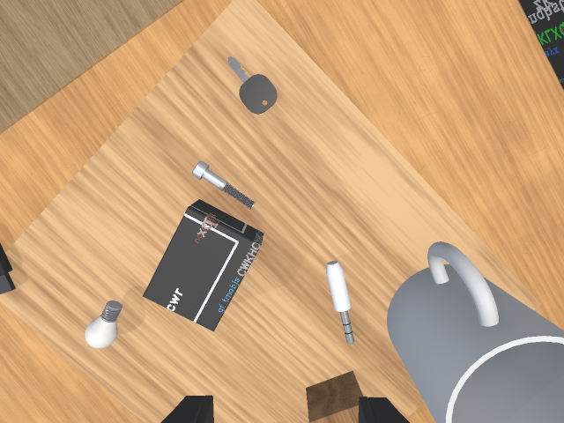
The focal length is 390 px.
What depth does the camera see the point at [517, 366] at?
27.3 cm

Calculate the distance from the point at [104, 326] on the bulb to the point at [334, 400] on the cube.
18.2 cm

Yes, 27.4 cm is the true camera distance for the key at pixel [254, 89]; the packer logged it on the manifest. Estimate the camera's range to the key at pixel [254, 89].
27.4 cm

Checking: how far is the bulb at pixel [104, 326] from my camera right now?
29 cm

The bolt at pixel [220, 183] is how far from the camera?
27.9 cm

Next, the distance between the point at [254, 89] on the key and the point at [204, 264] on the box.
12.8 cm

